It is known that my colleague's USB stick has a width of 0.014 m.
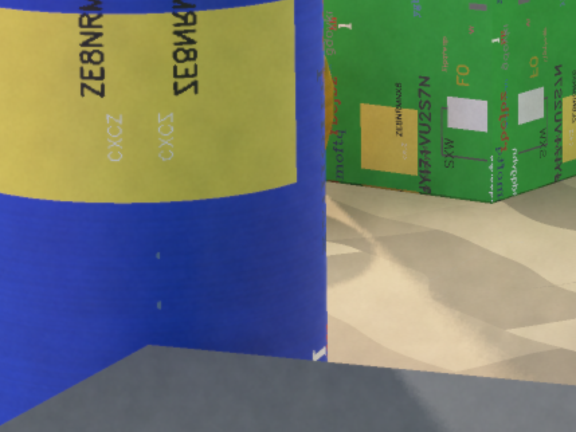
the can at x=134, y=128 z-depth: 0.72 m
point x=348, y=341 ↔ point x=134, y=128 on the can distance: 0.14 m
